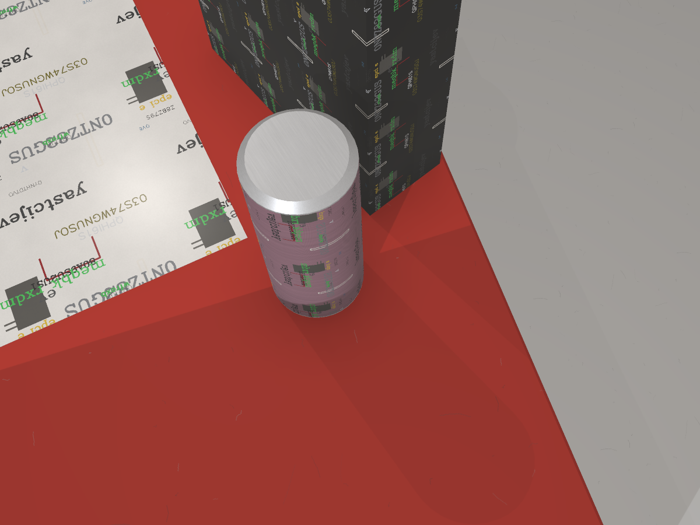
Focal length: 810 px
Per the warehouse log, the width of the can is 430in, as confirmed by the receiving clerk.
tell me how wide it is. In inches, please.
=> I think there's been a mix-up: it looks like 2in, not 430in.
